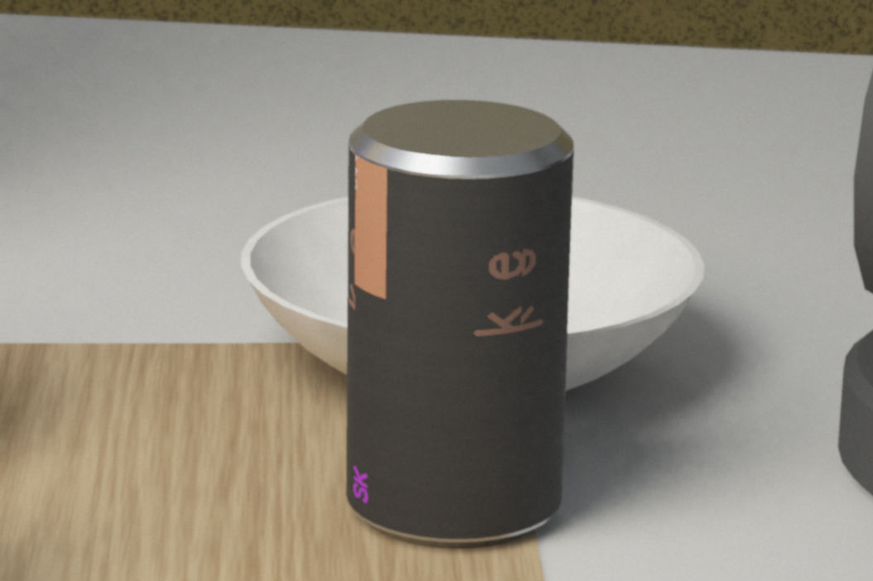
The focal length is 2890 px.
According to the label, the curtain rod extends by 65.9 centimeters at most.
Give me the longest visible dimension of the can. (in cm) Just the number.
13.4

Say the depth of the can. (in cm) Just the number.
82.9

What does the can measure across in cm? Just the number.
6.5

